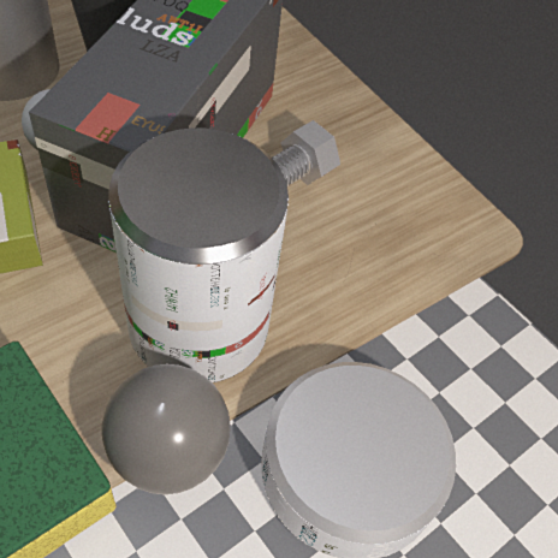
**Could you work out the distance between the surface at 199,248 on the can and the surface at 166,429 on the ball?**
Around 7.6 centimetres.

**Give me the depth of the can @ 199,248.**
Around 27.9 centimetres.

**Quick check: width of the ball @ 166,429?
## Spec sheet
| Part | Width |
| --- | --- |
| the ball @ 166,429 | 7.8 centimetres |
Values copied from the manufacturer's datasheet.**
7.8 centimetres.

